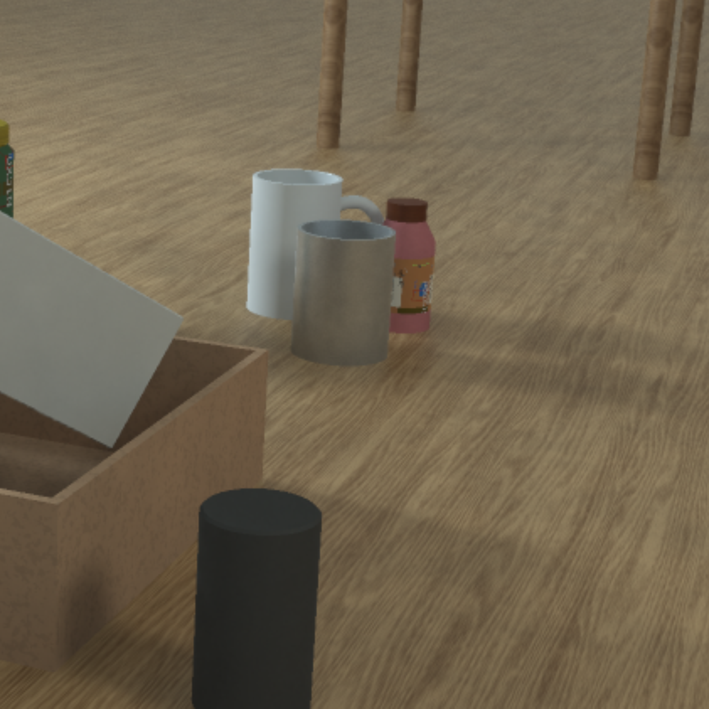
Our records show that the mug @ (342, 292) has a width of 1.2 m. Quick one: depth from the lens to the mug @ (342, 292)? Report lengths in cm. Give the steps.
1.2 m can't be right, so I'll go by the picture.
Physical size: about 6.7 cm
Edge pixels: (293, 289), (391, 295)
Size in pixels = sqrt((391 - 293)^2 + (295 - 289)^2) = 98 px
Focal length: about 1710 px
Depth = focal length * physical size / size in pixels = 1710 * 6.7 / 98 = 116.9 cm
